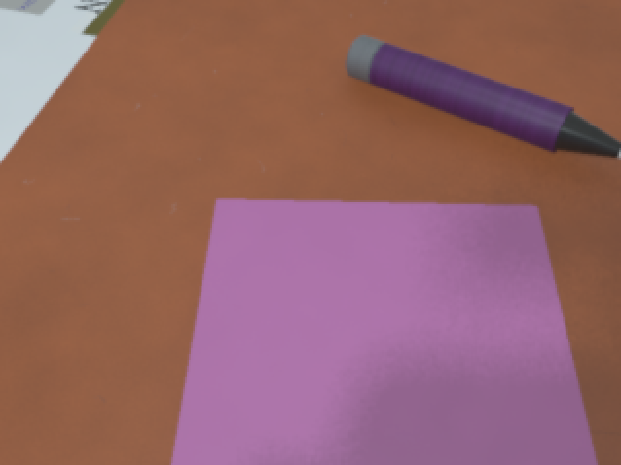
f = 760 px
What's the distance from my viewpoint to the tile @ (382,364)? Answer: 8.1 inches or so.
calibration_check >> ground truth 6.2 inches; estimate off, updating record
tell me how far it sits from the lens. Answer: 6.2 inches, going by the figure you gave.
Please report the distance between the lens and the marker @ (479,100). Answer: Depth: 8.2 inches.
